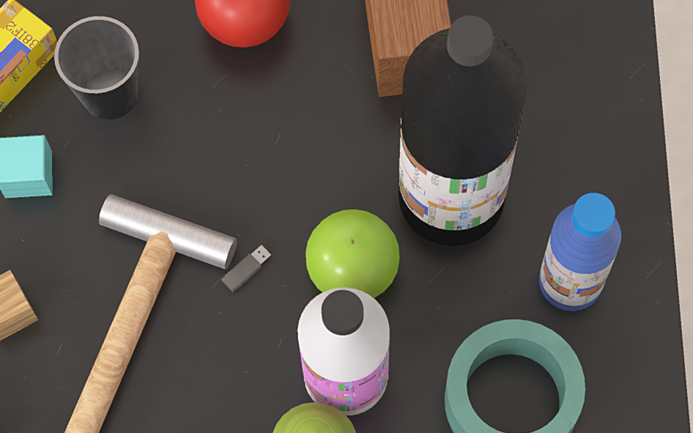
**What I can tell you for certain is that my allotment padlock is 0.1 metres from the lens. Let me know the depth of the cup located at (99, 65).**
Approximately 1.53 metres

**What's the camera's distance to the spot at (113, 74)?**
Approximately 1.54 metres

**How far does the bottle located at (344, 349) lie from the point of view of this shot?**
Approximately 1.31 metres

